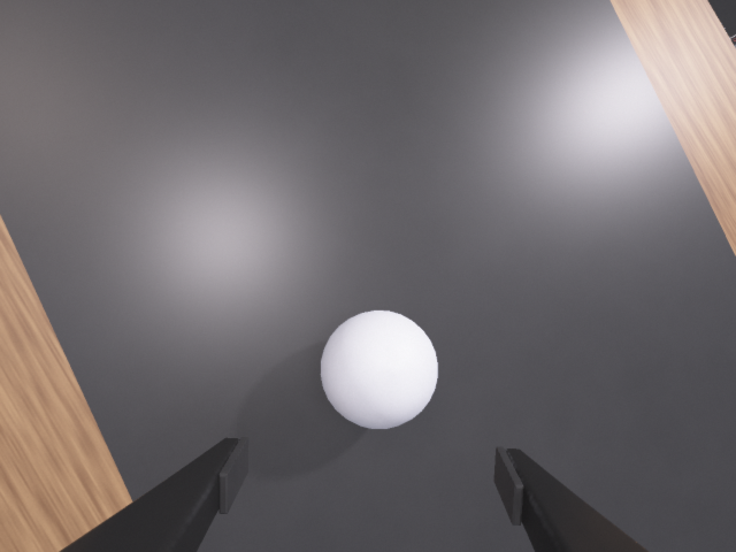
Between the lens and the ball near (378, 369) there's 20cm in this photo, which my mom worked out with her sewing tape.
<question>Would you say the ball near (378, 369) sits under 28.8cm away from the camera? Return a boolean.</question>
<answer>True</answer>
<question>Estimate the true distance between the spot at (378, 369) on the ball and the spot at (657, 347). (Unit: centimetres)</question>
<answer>~16cm</answer>
